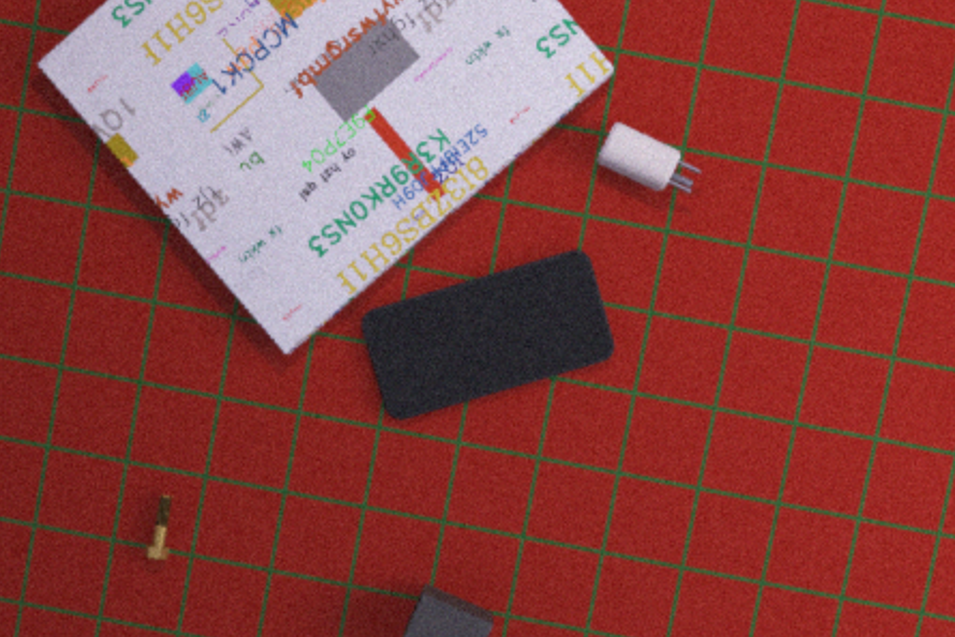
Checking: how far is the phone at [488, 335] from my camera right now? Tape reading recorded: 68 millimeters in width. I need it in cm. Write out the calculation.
Actual size ≈ 6.8 cm (your figure)
Endpoints: (472, 281), (503, 388)
Apparent size = √((503 - 472)² + (388 - 281)²) = 111 px
Focal length ≈ 1380 px
Distance from the camera = focal length · actual size / apparent size = 1380 · 6.8 / 111 = 84.5 cm
